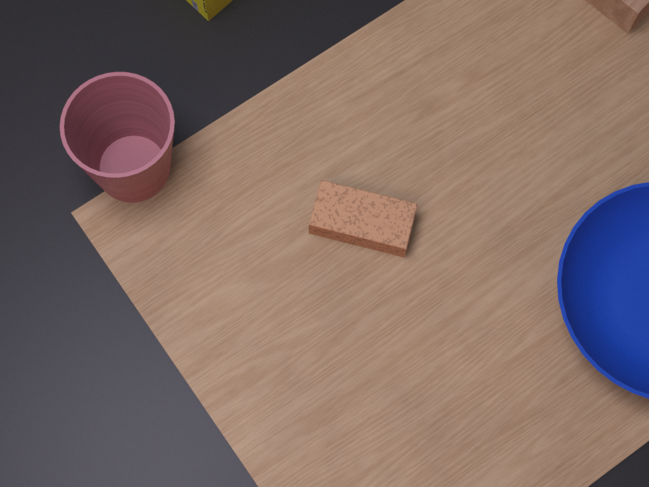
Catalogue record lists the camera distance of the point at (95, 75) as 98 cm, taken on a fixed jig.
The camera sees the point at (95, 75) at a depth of 98 cm.
